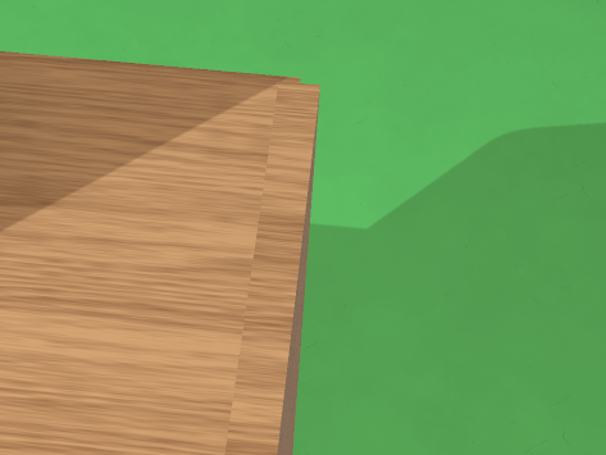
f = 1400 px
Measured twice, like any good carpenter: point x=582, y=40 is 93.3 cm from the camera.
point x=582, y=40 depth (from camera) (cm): 93.3
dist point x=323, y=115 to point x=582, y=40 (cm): 18.6
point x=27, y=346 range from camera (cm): 40.3
